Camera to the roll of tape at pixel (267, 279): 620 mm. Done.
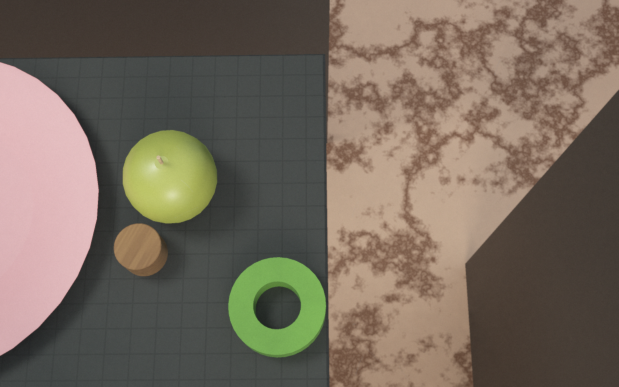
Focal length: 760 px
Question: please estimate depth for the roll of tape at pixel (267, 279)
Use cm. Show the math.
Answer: Depth = 62.0 cm, as given
So the depth is 62.0 cm.
